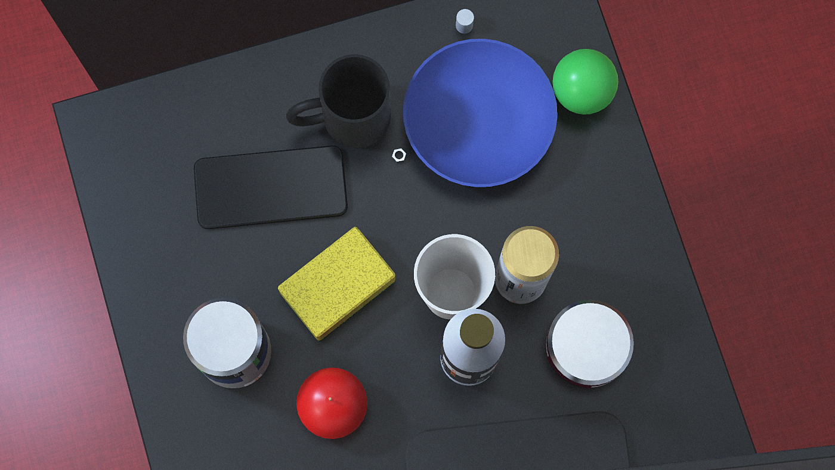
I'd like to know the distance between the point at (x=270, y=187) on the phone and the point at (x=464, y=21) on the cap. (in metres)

approximately 0.26 metres

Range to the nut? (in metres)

approximately 1.59 metres

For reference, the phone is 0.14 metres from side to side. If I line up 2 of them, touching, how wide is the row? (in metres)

0.28 metres

